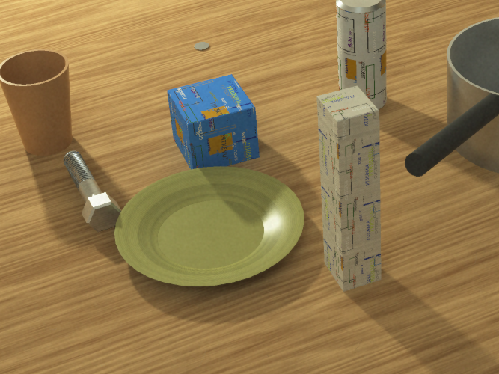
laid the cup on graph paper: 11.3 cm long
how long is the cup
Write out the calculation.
True span ≈ 11.3 cm, as given
So the length is 11.3 cm.
